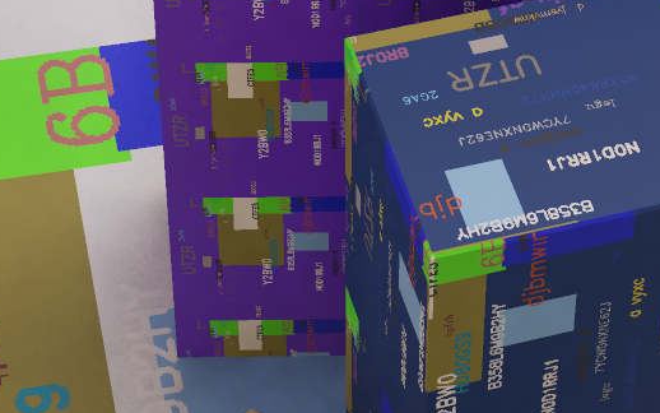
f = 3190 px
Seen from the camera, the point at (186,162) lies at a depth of 0.809m.
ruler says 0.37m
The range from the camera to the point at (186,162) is 0.37m.
